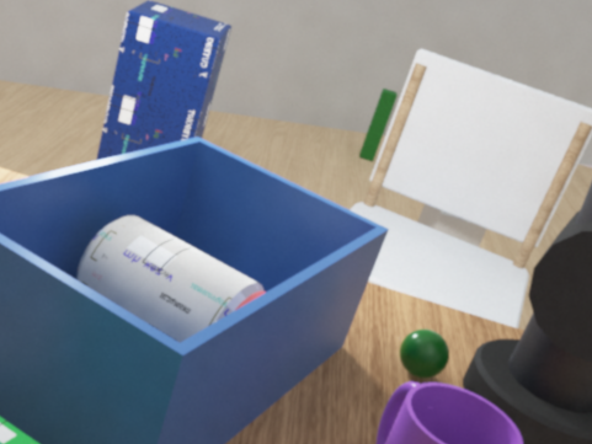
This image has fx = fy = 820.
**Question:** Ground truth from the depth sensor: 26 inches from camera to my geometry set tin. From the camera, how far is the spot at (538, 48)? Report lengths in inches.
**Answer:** Approx. 183 inches

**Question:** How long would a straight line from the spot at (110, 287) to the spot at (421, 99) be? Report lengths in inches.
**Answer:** Approx. 56.5 inches

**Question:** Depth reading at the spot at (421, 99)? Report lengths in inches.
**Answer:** Approx. 76.1 inches

